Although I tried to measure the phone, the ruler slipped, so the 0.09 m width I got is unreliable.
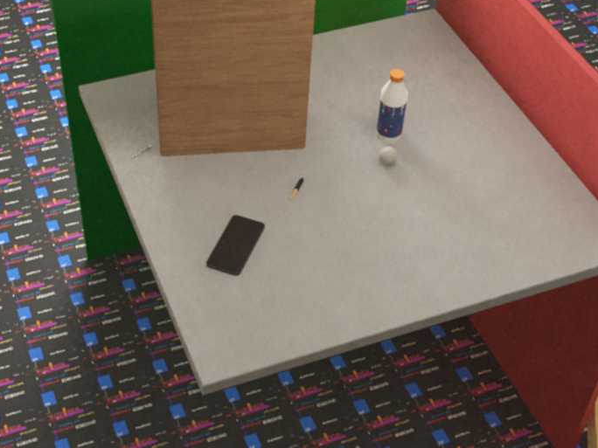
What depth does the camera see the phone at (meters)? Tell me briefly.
The camera is separated from the phone by 2.14 m.

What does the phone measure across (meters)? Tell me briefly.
For the phone, the width is 0.07 m.

